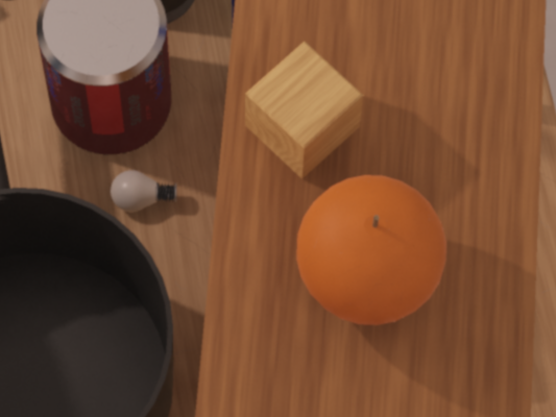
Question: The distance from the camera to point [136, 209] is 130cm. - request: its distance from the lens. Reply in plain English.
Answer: 130cm.

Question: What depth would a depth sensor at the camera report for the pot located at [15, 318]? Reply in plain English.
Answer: Depth: 128.4cm.

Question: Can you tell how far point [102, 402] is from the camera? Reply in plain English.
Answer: That's 126.7cm.

